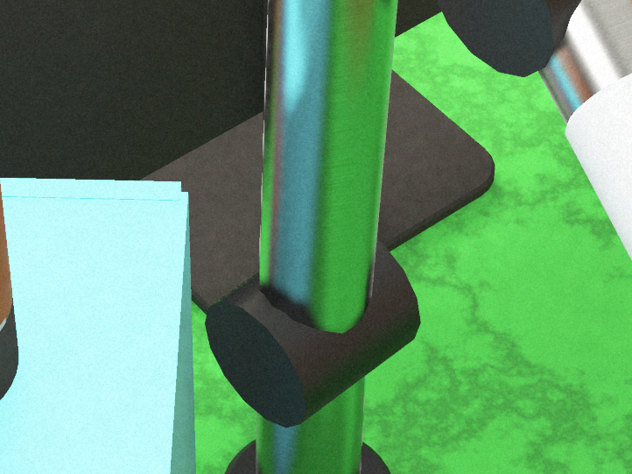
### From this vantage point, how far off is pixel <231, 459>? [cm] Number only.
141.2

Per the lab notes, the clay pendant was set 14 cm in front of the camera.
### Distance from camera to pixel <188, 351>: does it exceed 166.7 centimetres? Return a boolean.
False

